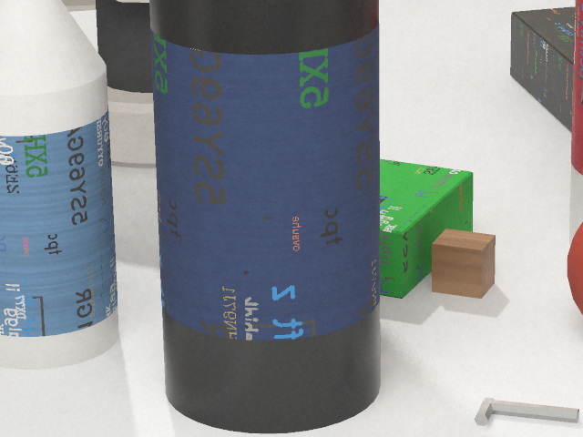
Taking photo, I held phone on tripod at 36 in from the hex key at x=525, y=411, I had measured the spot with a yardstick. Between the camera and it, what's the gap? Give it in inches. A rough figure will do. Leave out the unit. 36
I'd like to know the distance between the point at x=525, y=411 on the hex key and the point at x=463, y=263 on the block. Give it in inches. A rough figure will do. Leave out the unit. 5
